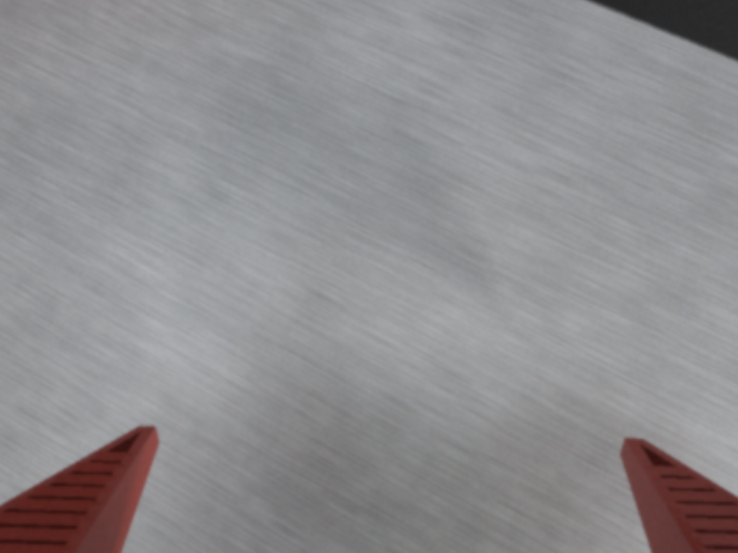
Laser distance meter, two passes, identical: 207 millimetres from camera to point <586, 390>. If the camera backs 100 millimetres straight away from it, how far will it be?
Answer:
307 millimetres
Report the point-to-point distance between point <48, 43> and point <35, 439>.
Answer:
153 millimetres
